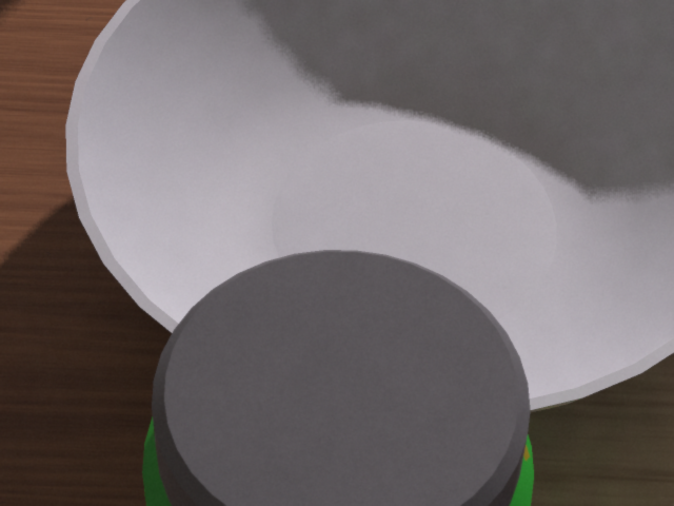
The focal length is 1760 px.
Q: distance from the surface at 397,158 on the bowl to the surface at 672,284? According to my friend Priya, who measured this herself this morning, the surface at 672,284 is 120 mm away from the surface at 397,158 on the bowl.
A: A string stretched from the surface at 397,158 on the bowl to the surface at 672,284 would measure 120 mm.
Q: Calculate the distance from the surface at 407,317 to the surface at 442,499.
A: The distance from the surface at 407,317 to the surface at 442,499 is 44 mm.
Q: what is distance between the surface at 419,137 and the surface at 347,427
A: In the real scene, the surface at 419,137 and the surface at 347,427 are separated by 327 mm, point to point.
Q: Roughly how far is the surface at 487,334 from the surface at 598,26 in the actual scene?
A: In the real scene, the surface at 487,334 and the surface at 598,26 are separated by 324 mm, point to point.
